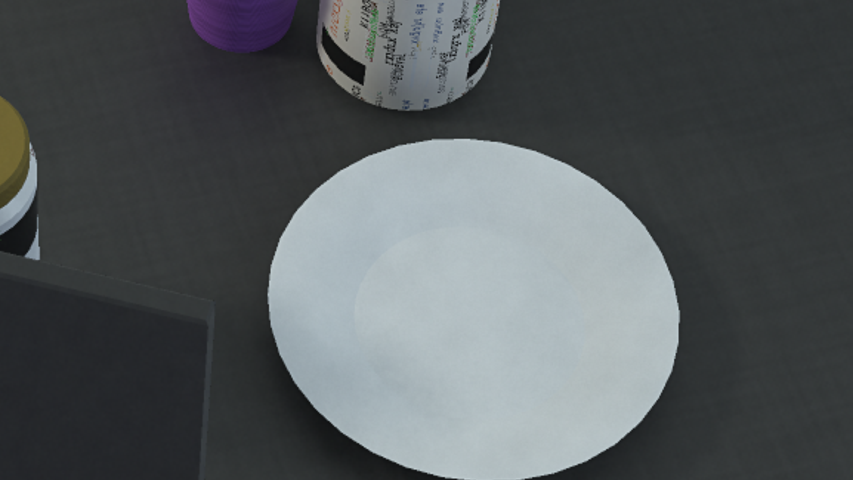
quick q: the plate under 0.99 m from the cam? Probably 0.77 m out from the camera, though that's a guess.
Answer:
no
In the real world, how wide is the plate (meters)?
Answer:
Looks like 0.18 m.
